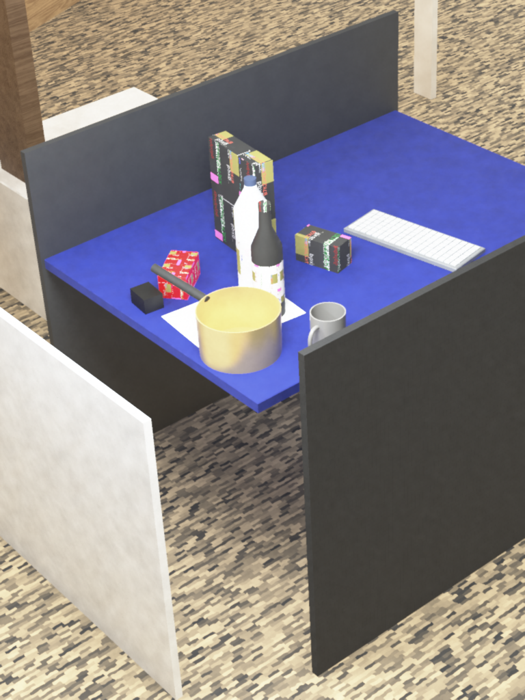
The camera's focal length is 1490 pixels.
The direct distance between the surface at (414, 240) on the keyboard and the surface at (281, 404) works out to 2.9 ft.
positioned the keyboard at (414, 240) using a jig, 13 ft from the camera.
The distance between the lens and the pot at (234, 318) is 12 ft.
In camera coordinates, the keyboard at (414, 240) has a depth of 13 ft.
